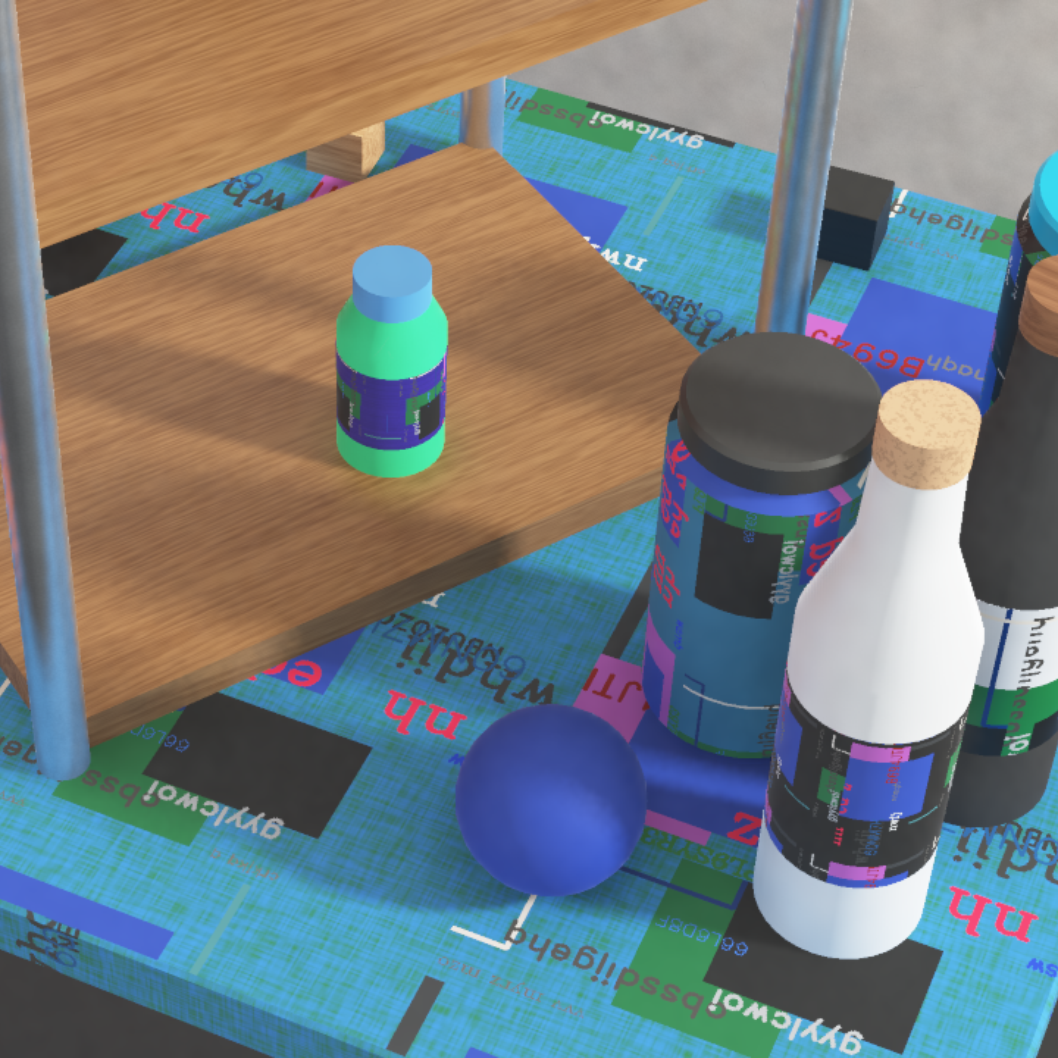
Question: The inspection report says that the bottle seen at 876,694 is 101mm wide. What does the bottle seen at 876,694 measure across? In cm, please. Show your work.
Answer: Physical span ≈ 10.1 cm (from the question)
There's nothing to calculate: the width is 10.1 cm.
